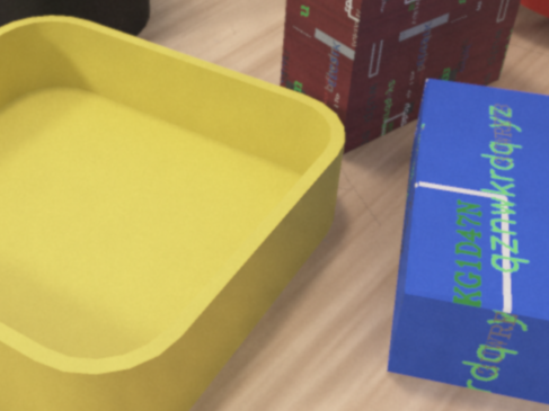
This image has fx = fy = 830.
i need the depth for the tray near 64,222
~226mm.

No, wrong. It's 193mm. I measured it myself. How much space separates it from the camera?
193mm.

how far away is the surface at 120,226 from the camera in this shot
~193mm.

